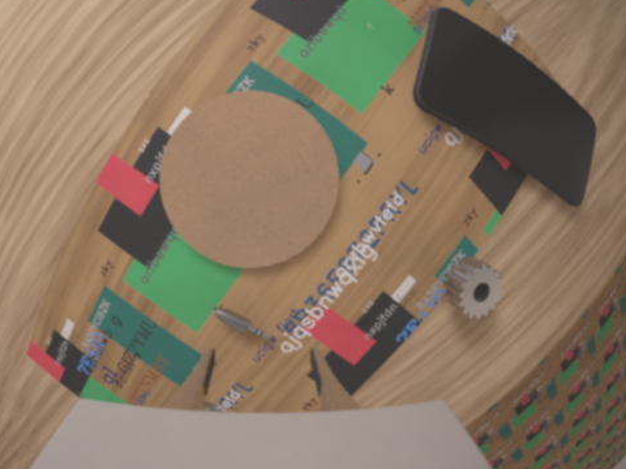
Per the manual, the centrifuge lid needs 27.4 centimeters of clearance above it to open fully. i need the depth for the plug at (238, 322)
18.1 centimeters
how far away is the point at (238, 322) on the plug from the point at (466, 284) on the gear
13.7 centimeters
